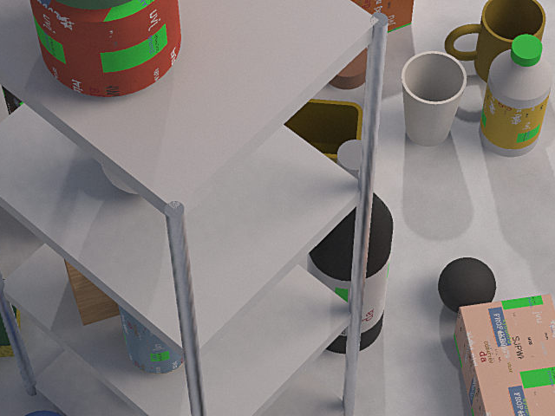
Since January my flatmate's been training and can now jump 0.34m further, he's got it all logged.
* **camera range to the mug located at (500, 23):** 1.73m
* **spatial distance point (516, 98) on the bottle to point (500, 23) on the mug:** 0.17m
